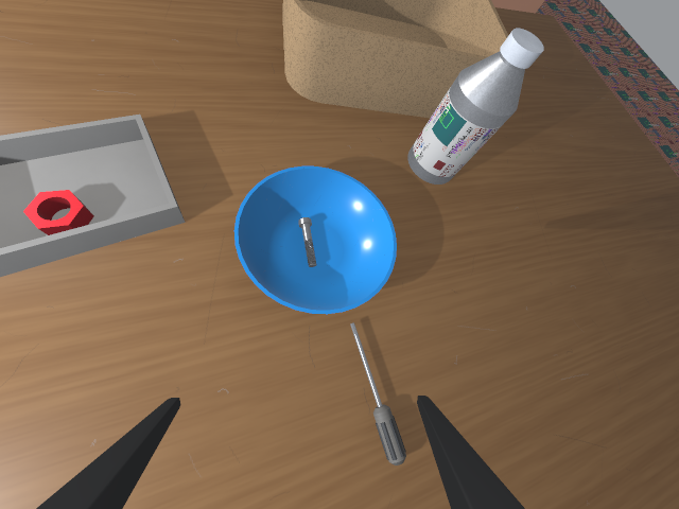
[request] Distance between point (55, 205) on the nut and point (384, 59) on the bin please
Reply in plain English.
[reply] Just about 34 cm.
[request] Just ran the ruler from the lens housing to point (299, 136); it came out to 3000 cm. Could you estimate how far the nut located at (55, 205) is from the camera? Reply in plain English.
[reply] About 23.2 cm from the camera.
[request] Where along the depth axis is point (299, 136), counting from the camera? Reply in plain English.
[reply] It looks closer to 33.5 cm, so I'd double-check that 3000 cm.
